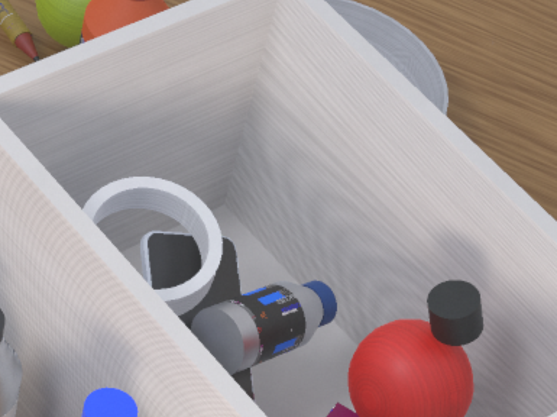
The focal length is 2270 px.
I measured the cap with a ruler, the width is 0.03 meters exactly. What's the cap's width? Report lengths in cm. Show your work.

True size = 3.0 cm (given)
No estimate is needed, so the answer is 3.0 cm.
